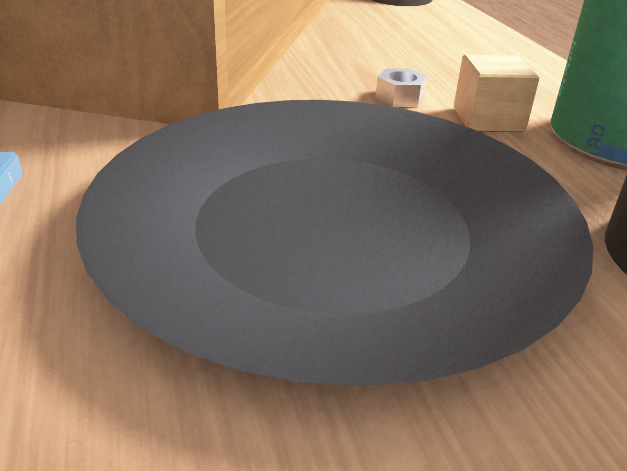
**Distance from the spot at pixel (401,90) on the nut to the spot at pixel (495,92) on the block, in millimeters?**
54

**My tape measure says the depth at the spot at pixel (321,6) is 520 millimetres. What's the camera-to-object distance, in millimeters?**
520

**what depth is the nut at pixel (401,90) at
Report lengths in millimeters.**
353

